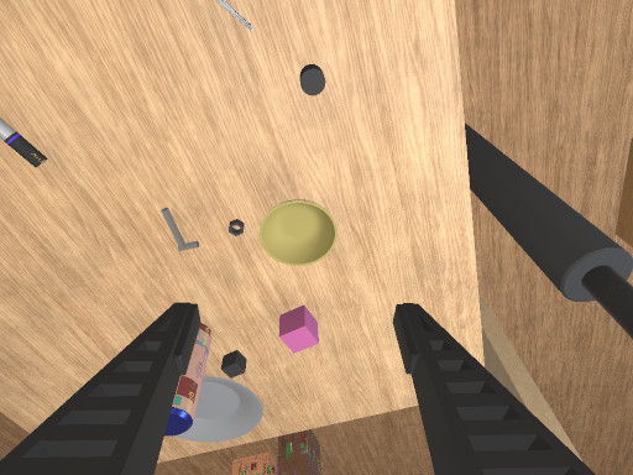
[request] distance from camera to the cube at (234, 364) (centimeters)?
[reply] Close to 53.4 centimeters.
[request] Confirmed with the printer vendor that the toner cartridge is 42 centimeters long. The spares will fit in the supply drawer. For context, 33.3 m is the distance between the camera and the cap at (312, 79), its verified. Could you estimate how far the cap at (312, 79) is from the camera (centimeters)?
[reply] It looks closer to 33.3 centimeters, so I'd double-check that 33.3 m.
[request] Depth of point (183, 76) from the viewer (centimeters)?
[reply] Maybe 34.8 centimeters.
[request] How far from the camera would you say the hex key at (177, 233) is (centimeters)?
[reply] Depth: 43.1 centimeters.
